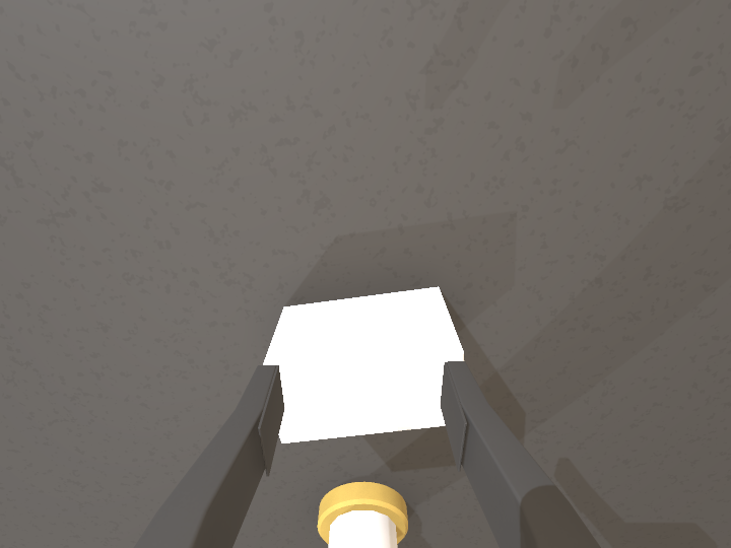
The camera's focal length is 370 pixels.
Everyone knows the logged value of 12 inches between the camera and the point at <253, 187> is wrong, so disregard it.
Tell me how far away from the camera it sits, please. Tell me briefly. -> That's 9.4 inches.
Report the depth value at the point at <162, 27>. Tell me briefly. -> About 7.9 inches.
